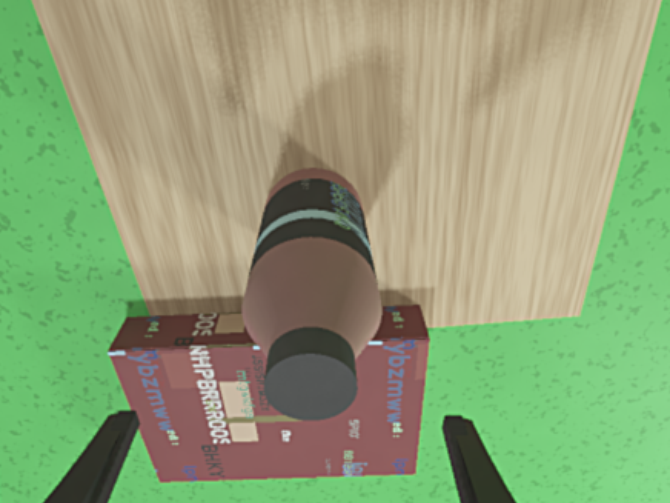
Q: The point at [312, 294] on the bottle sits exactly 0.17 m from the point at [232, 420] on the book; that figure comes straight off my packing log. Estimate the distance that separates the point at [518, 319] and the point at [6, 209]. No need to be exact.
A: Approx. 0.3 m
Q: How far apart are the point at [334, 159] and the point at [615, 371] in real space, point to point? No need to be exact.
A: Approx. 0.24 m
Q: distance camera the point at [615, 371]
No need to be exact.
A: Approx. 0.32 m
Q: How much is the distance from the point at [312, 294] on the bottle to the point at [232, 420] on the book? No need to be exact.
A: 0.17 m
